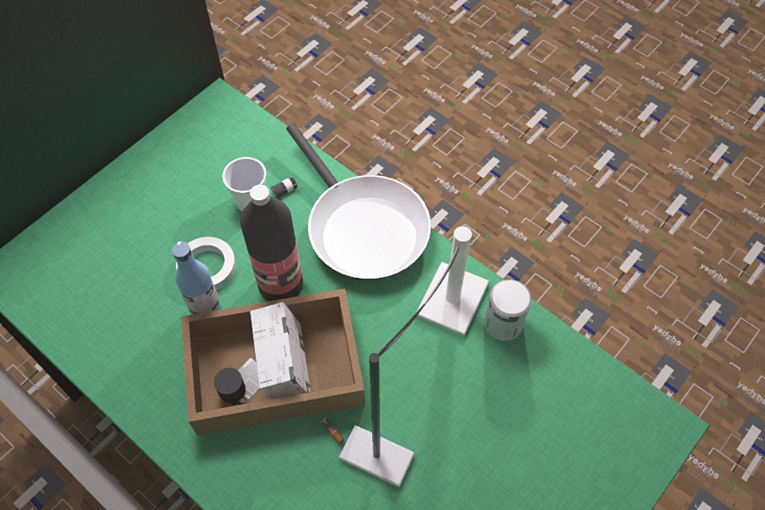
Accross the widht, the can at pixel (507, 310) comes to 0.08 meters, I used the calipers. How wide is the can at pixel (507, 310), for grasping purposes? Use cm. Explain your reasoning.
True size = 8.0 cm, as given
So the width is 8.0 cm.
